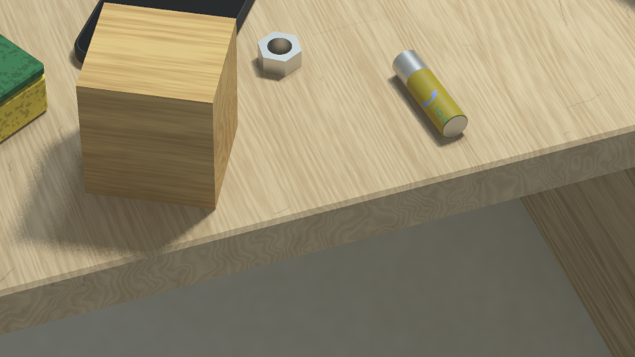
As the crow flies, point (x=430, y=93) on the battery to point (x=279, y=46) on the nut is 8.3 centimetres.
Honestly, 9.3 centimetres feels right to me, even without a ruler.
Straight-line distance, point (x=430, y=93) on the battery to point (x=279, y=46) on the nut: 8.3 centimetres.
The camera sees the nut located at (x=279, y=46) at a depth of 106.8 centimetres.
